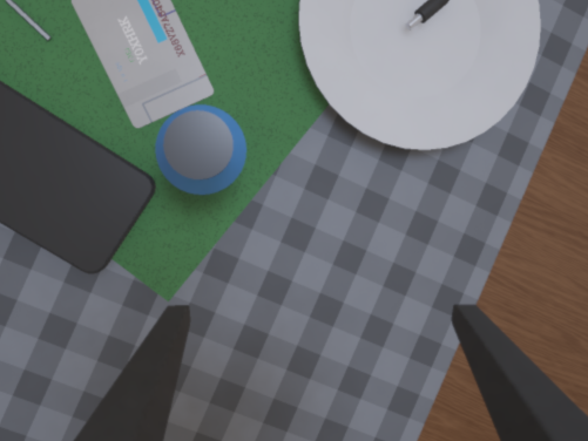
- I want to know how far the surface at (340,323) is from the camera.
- 32.7 cm
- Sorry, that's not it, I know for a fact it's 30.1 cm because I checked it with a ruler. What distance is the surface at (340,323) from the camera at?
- 30.1 cm
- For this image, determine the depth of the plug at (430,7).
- 28 cm
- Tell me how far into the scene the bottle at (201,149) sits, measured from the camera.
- 19.4 cm
